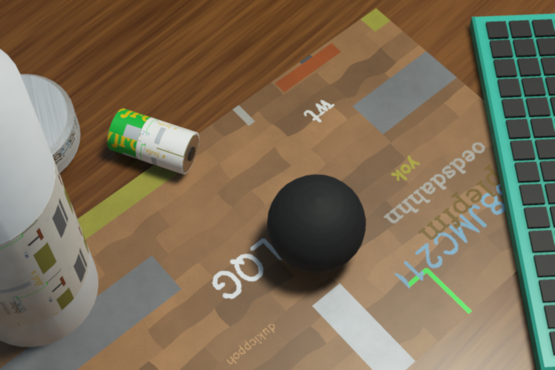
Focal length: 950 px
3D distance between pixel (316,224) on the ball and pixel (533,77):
23.8 centimetres
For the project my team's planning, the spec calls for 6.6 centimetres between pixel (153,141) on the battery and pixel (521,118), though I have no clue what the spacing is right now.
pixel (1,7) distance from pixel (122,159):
18.6 centimetres
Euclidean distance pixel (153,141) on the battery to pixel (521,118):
28.1 centimetres
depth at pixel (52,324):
62.8 centimetres
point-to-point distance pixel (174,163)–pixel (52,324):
14.7 centimetres
